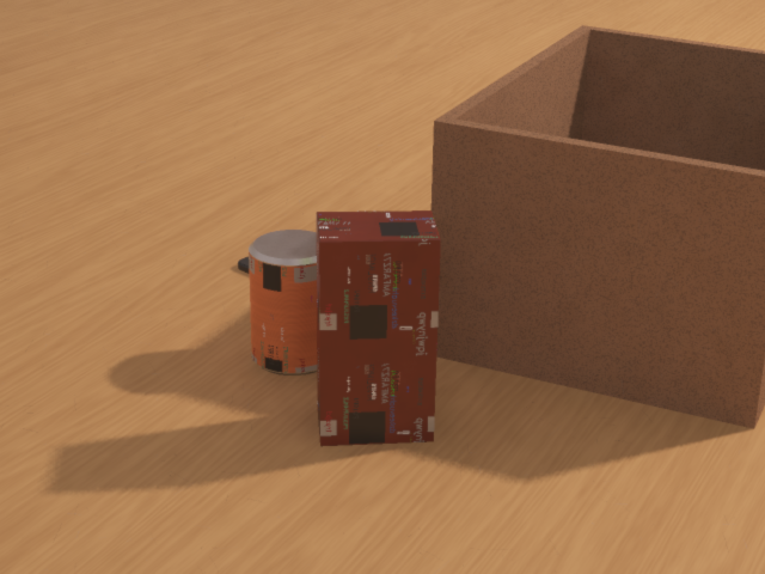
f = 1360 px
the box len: 184mm
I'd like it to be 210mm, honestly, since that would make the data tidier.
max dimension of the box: 184mm
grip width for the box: 91mm
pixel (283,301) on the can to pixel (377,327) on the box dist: 140mm
